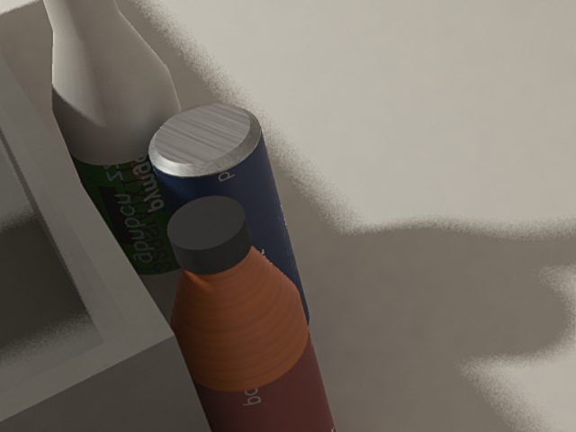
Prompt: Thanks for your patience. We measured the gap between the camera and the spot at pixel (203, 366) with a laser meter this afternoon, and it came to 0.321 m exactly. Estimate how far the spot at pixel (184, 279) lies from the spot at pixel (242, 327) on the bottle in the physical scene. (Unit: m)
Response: 0.021 m

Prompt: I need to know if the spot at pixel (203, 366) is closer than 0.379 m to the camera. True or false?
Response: true

